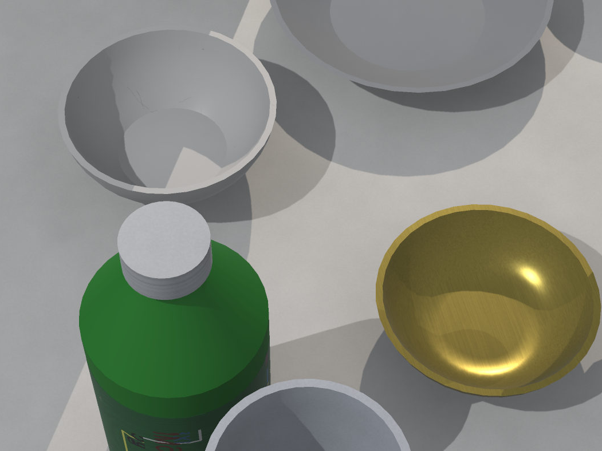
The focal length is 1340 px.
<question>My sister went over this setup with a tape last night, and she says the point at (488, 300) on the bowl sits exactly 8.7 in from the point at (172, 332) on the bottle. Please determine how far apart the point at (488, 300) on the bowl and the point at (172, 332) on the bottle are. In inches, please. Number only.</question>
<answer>8.7</answer>
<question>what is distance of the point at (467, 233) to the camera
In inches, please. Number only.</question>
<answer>26.5</answer>
